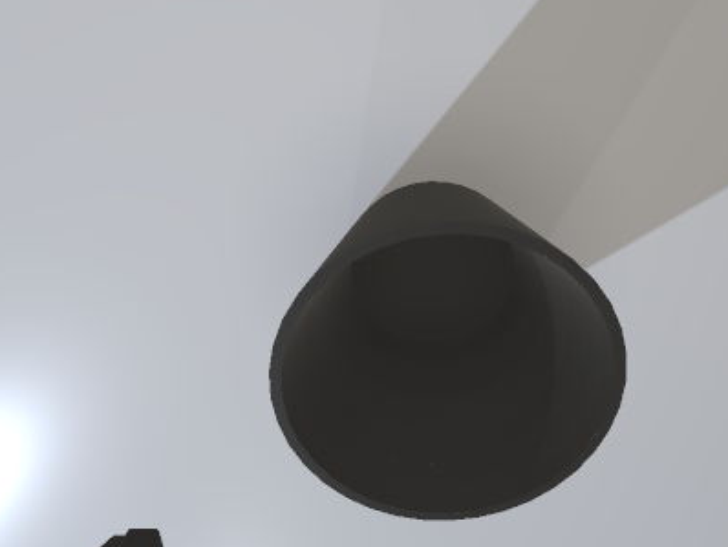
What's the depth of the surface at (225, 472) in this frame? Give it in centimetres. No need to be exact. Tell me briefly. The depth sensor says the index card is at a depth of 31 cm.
27 cm, roughly.
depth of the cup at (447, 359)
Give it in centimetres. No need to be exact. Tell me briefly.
Its depth is about 23 cm.
